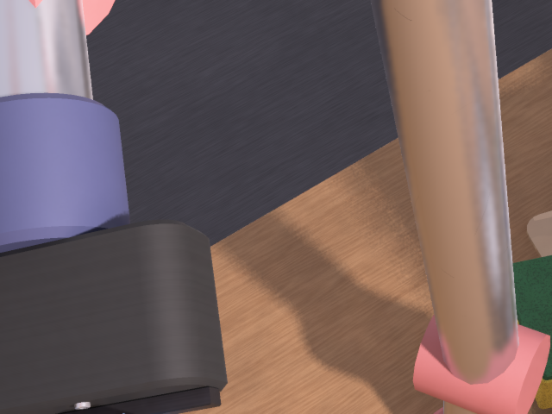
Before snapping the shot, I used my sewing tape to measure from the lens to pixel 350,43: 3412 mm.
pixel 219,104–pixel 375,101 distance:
397 mm.
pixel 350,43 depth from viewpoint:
3412 mm.
